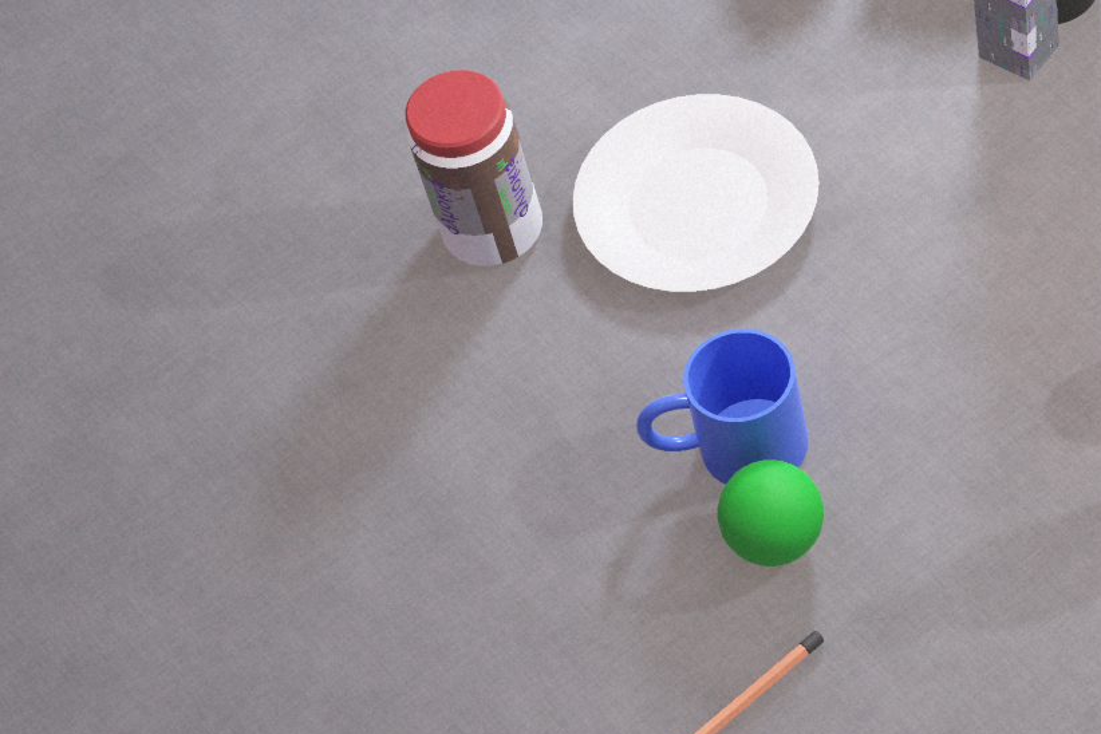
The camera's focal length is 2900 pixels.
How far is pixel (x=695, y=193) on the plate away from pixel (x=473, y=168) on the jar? About 0.18 m apart.
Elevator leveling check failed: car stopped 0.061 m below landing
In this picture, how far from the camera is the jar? Maybe 1.93 m.
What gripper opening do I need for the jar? That'd be about 0.07 m.
